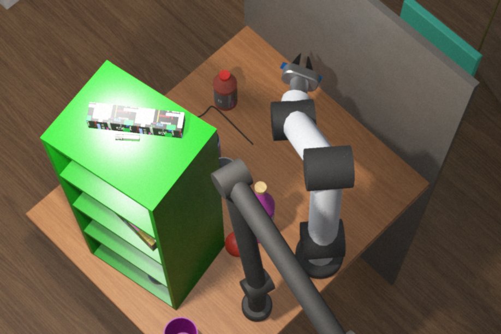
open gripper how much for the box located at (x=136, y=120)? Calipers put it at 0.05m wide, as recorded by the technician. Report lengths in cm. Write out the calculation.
True span ≈ 5.0 cm (as stated)
Answer: 5.0 cm
